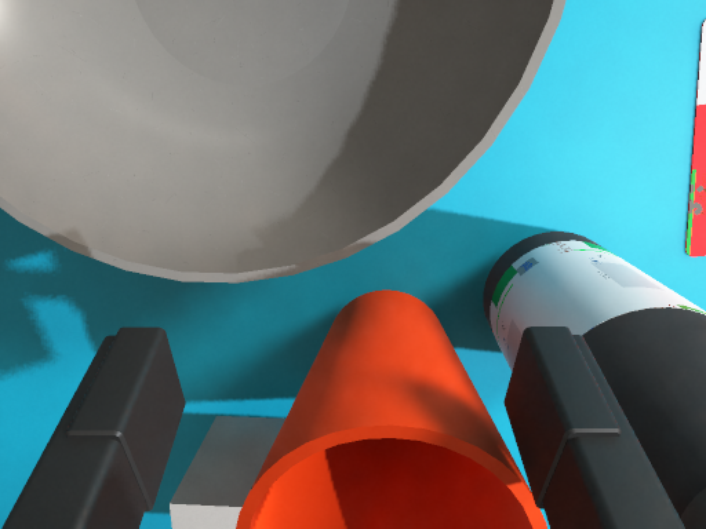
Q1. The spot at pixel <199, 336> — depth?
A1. Somewhere near 8.8 inches.

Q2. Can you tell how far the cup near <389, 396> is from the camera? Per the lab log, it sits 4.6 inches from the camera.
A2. The depth is 4.6 inches.

